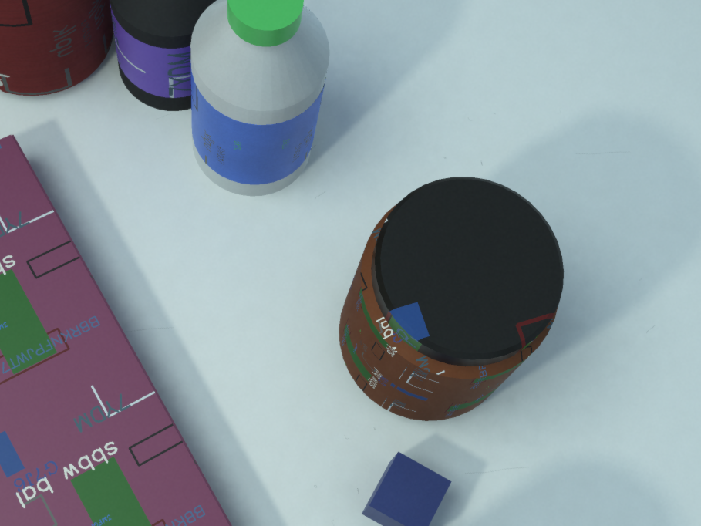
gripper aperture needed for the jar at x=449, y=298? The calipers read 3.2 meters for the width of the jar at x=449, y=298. About 0.082 meters, going by the photo. Is 3.2 meters a typo?
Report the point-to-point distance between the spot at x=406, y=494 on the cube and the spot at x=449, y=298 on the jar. about 0.106 meters
